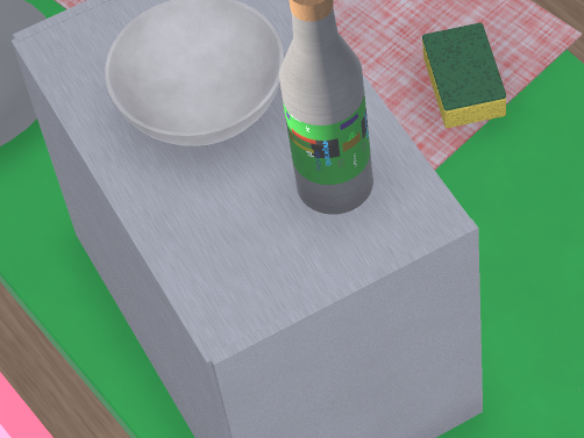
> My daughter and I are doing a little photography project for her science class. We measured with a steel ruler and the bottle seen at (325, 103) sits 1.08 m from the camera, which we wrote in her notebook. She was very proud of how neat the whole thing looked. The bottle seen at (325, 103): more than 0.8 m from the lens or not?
yep
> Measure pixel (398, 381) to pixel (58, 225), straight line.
0.35 m
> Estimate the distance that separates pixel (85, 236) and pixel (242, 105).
0.24 m
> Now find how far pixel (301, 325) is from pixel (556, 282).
0.33 m
